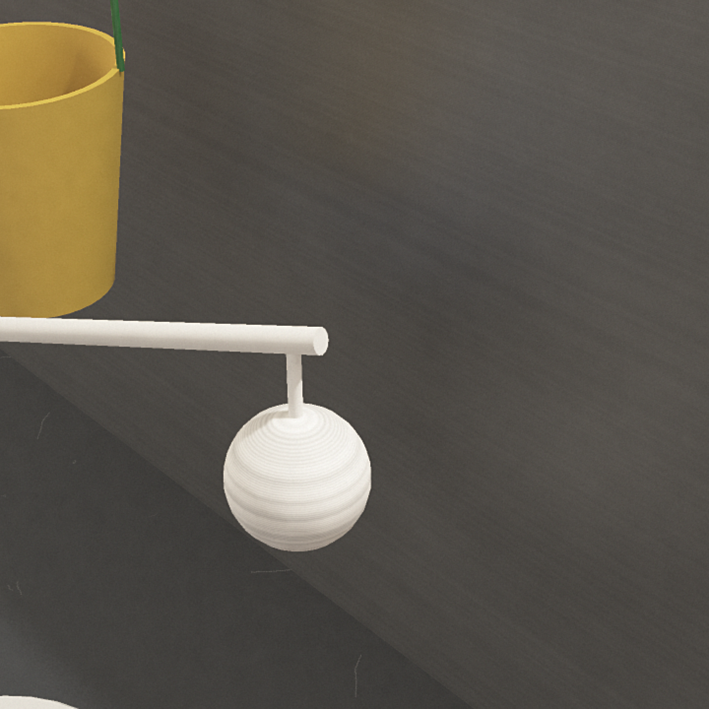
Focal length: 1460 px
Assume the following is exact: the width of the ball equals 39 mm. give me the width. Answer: 39 mm
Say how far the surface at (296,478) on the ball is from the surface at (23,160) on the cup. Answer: 213 mm
